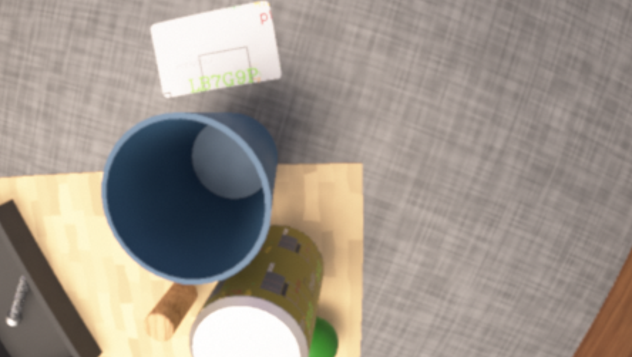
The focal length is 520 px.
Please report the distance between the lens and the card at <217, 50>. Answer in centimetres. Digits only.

34.4

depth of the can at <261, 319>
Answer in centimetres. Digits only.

25.3

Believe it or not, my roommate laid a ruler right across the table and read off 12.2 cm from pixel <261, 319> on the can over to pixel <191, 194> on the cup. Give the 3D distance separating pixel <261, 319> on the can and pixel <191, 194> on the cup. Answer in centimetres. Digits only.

12.2

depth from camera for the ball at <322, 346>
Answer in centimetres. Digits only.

34.7

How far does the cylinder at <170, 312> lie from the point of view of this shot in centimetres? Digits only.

33.7

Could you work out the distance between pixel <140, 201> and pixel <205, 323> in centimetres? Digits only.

8.3

